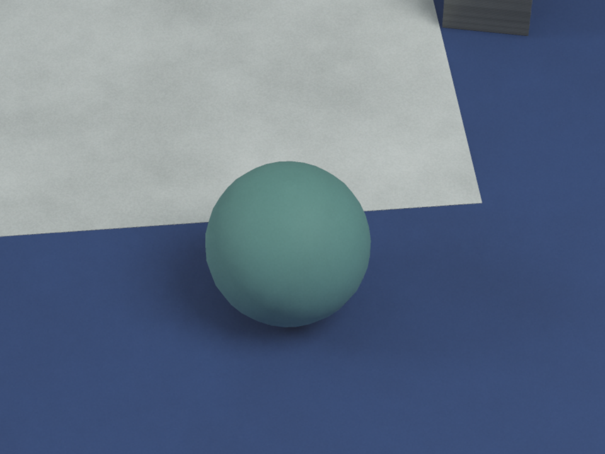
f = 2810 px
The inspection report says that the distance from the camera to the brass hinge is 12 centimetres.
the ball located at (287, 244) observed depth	93.6 centimetres
